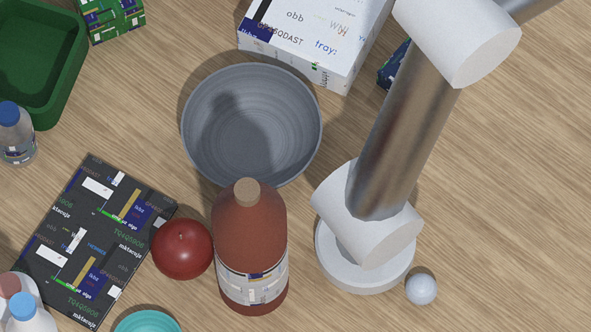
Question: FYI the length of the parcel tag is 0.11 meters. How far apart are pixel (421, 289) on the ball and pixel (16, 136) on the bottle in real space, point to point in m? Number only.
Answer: 0.53

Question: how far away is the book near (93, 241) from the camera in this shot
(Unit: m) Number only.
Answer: 3

